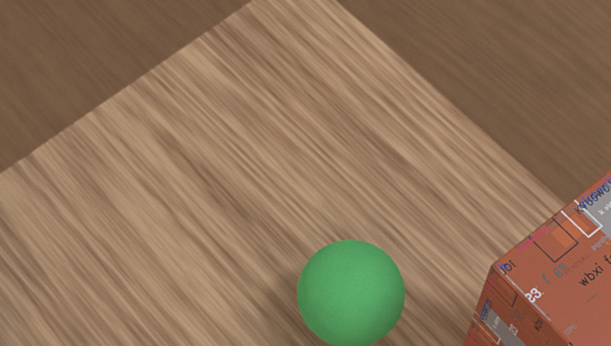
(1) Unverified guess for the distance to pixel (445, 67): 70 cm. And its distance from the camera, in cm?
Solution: Approx. 143.5 cm.
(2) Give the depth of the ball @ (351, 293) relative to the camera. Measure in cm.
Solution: Approx. 52.4 cm.
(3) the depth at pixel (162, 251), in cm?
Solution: Approx. 59.7 cm.
